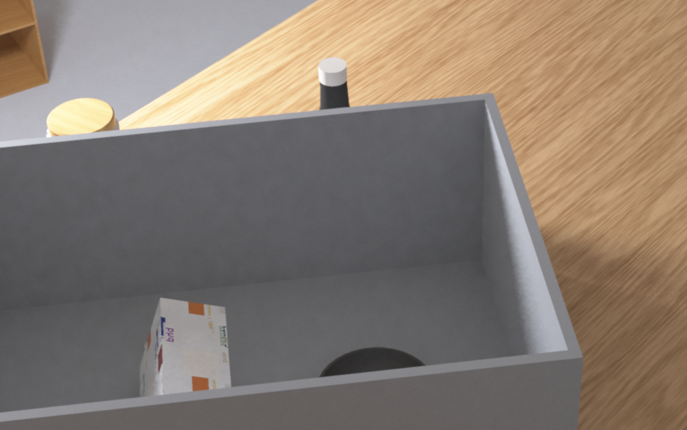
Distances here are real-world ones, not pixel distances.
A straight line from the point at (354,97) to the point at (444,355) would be 0.5 m long.
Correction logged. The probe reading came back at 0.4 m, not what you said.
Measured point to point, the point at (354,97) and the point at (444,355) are 0.4 m apart.
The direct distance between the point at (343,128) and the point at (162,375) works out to 0.3 m.
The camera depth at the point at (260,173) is 1.3 m.
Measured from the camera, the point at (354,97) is 1.6 m away.
